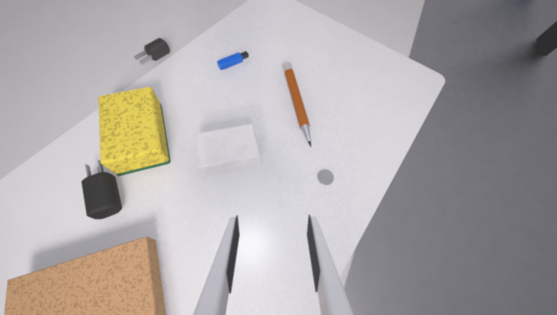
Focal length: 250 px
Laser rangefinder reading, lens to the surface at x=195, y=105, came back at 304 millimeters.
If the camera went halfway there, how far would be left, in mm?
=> 152 millimeters
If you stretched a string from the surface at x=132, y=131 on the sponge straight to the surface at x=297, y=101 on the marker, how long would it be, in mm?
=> 181 millimeters
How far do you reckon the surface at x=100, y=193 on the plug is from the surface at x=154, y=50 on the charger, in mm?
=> 191 millimeters
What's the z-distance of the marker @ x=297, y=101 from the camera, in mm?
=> 302 millimeters
